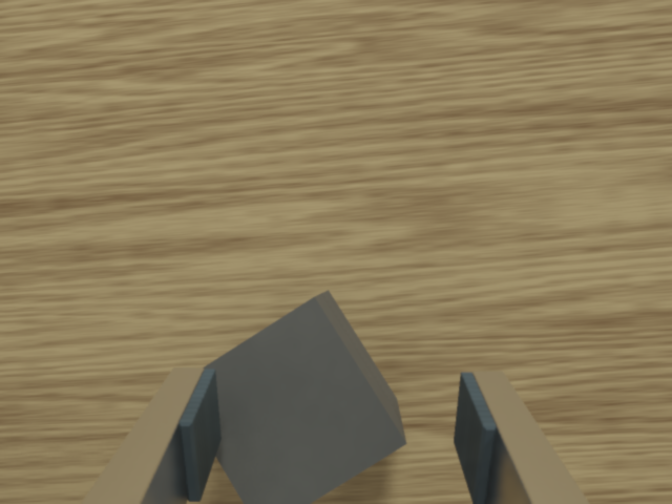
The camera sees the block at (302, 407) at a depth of 10.7 cm.
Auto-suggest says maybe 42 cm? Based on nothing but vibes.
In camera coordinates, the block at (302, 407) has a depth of 10.7 cm.
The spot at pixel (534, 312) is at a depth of 14.1 cm.
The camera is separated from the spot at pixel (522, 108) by 14.4 cm.
